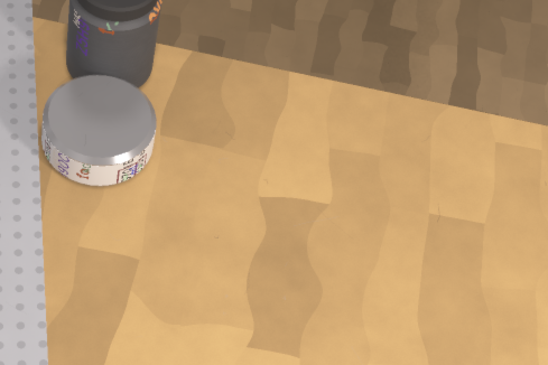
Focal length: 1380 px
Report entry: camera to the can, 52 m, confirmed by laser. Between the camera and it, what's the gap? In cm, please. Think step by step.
52 m can't be right, so I'll go by the picture.
Real size ≈ 8.2 cm
Edges: (43, 125), (153, 134)
Apparent size = √((153 - 43)² + (134 - 125)²) = 110 px
Distance = focal length × real size / apparent size = 1380 × 8.2 / 110 = 102.9 cm
